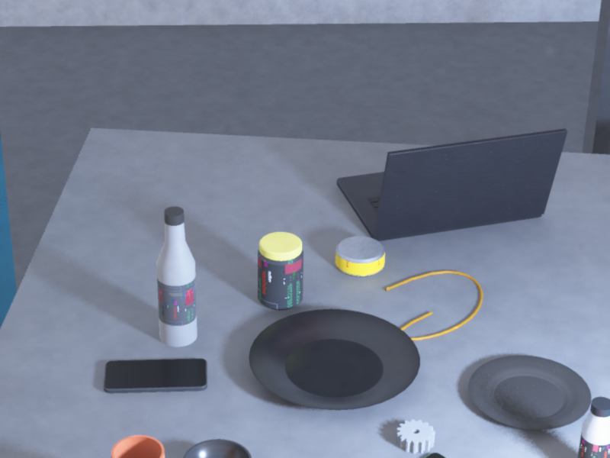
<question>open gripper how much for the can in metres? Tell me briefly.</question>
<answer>Approximately 0.08 m.</answer>
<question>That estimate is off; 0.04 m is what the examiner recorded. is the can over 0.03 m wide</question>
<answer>Yes</answer>
